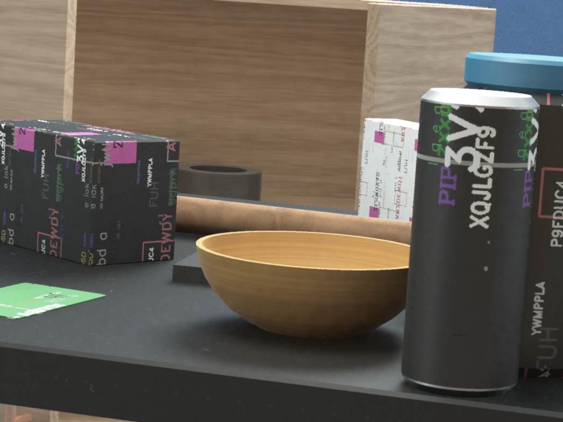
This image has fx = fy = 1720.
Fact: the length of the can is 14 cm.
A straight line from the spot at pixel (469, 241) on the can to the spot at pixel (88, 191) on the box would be 36.4 cm long.
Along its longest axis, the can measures 14 cm.
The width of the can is 5.4 cm.
